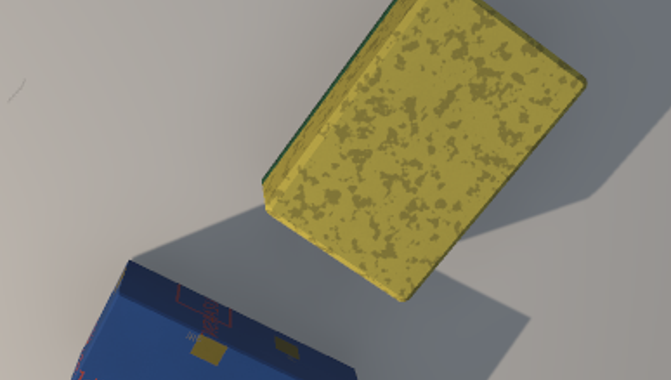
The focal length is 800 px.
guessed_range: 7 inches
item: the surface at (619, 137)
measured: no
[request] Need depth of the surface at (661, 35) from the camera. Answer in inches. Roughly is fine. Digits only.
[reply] 11
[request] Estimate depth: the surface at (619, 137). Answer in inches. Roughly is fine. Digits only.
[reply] 12
